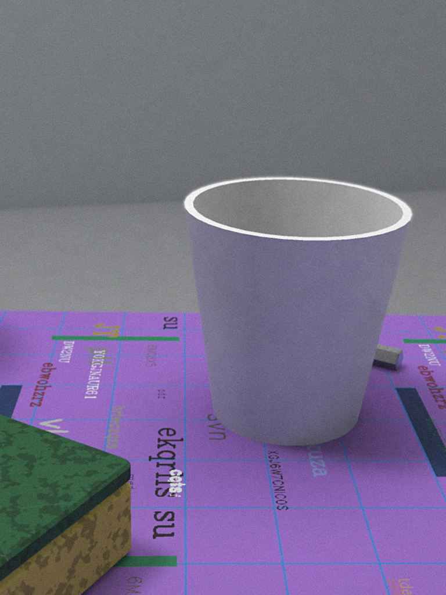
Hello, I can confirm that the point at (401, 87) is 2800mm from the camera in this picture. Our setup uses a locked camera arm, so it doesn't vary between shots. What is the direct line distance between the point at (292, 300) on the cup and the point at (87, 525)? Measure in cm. It comes to 9 centimeters.
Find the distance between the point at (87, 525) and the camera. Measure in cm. The depth is 22.3 centimeters.
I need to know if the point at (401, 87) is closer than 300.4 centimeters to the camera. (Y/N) Y
